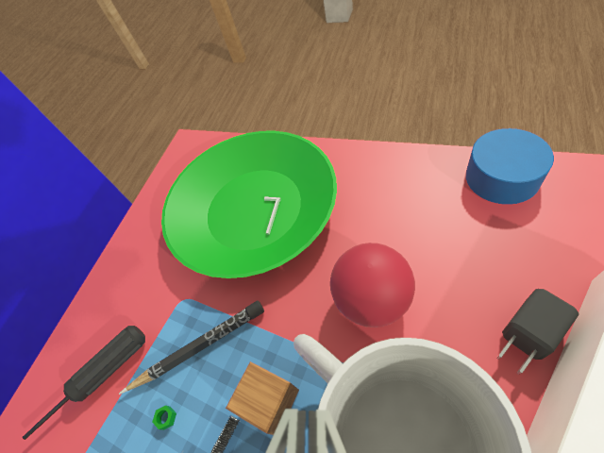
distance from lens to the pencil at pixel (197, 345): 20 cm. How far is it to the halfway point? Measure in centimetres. 10
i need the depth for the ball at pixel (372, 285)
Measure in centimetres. 16.4
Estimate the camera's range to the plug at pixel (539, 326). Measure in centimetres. 16
